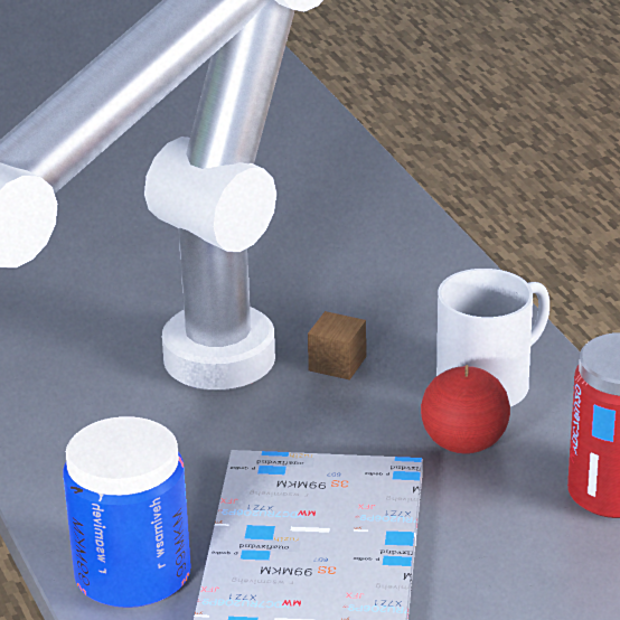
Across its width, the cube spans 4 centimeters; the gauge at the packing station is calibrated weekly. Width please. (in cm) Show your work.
Real size = 4.0 cm, as given
Answer: 4.0 cm
